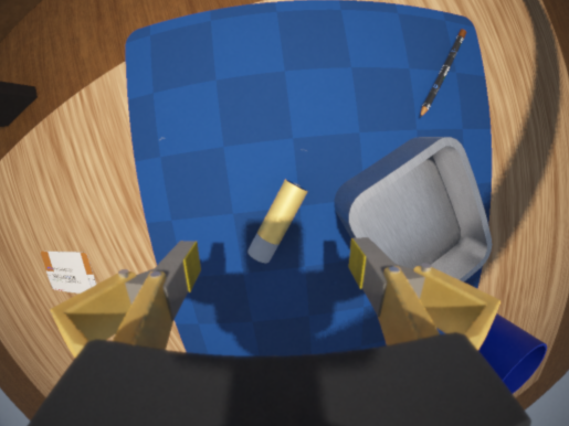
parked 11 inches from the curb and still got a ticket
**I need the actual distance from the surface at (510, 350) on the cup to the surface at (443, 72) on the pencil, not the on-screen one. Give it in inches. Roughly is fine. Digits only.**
12

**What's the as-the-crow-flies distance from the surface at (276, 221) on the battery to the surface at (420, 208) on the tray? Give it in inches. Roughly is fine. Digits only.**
5

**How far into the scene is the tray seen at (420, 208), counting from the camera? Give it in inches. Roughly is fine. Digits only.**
9

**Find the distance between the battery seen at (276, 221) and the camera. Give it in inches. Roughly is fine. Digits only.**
8

